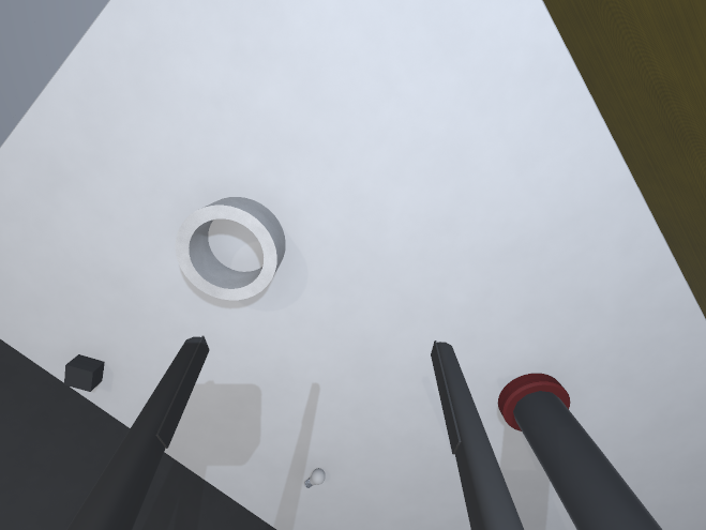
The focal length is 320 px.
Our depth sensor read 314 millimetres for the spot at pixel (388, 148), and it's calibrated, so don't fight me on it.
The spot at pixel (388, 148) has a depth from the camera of 314 millimetres.
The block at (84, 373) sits 383 millimetres from the camera.
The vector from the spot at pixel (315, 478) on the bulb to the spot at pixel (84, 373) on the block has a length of 326 millimetres.
